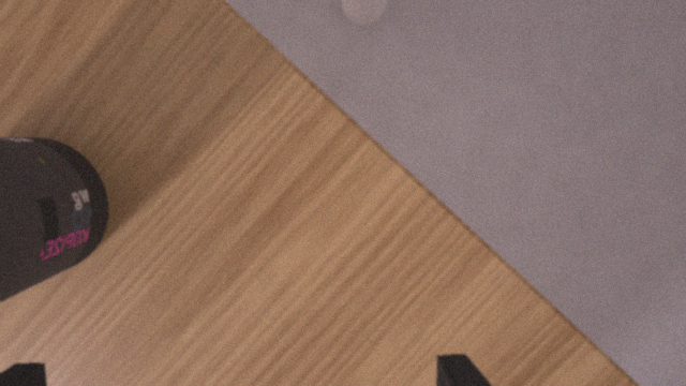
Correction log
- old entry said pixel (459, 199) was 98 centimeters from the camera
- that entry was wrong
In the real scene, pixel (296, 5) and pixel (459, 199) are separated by 53.7 centimeters, point to point.
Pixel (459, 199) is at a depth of 104.8 centimeters.
